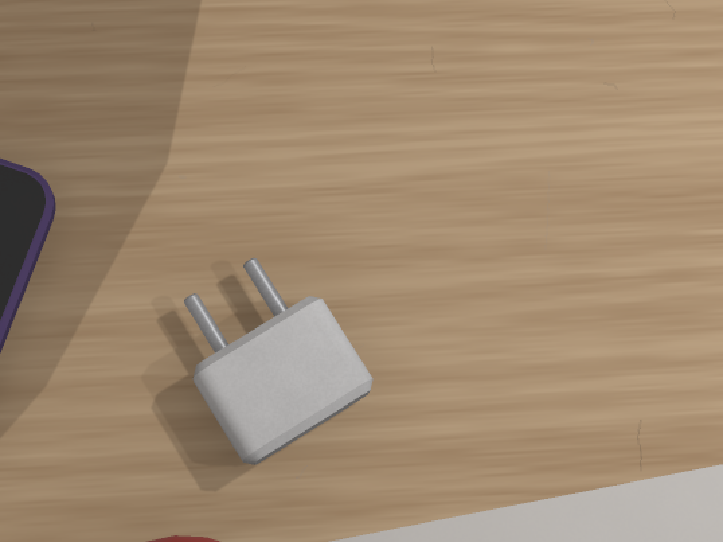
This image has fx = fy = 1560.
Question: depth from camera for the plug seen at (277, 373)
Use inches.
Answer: approximately 16 inches

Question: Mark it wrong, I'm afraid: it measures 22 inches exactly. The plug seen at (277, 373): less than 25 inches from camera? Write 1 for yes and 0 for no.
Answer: 1

